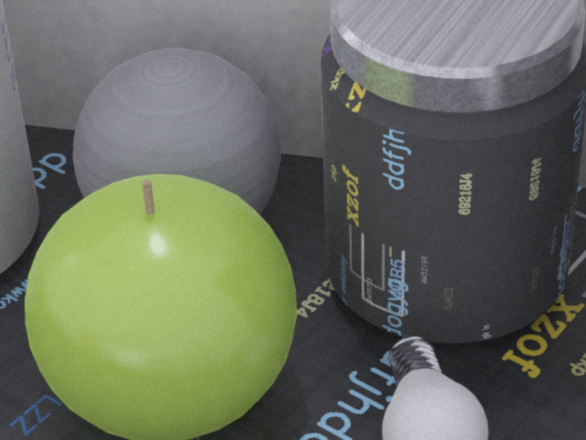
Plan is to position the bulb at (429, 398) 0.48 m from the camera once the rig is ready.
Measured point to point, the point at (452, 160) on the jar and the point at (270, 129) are 0.083 m apart.
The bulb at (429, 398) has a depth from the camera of 0.426 m.
